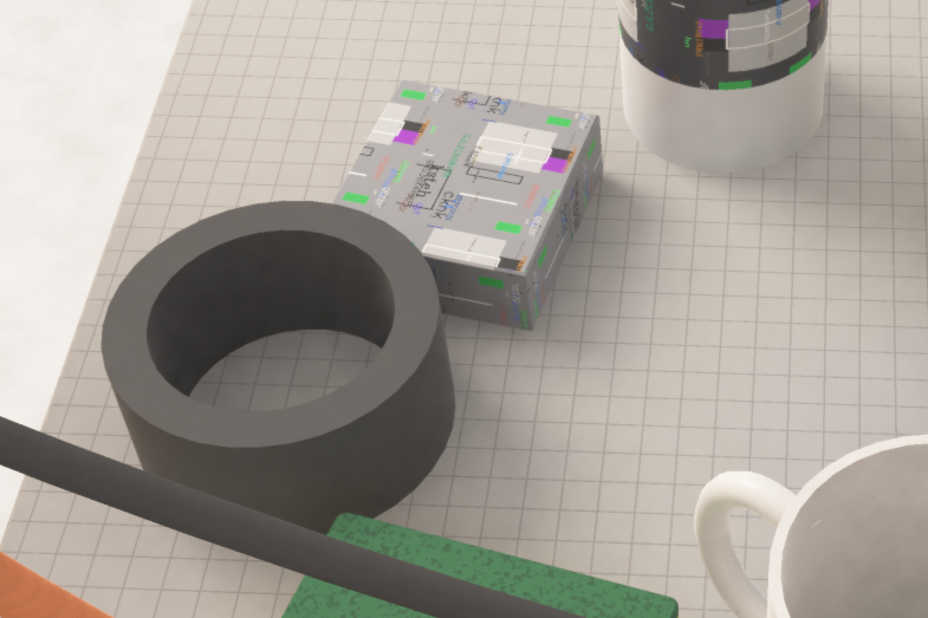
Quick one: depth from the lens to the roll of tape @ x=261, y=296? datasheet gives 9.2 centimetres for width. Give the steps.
Actual size = 9.2 cm (from the question)
Opposite edges: (126, 425), (441, 314)
Apparent size = √((441 - 126)² + (425 - 314)²) = 334 px
Focal length ≈ 1940 px
Distance = focal length × actual size / apparent size = 1940 × 9.2 / 334 = 53.4 cm
